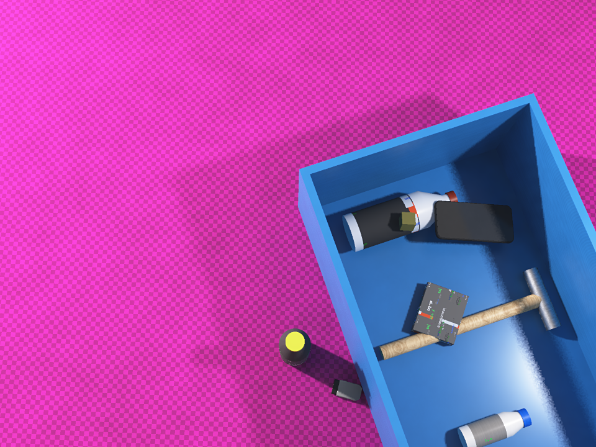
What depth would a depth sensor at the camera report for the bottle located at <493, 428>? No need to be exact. 1.3 m
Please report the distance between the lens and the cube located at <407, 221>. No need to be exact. 1.4 m
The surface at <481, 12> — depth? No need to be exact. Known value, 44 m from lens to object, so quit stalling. About 1.6 m, going by the photo. Is 44 m a typo?
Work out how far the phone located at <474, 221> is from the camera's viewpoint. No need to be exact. 1.4 m
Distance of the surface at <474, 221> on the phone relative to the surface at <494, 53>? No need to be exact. 0.4 m
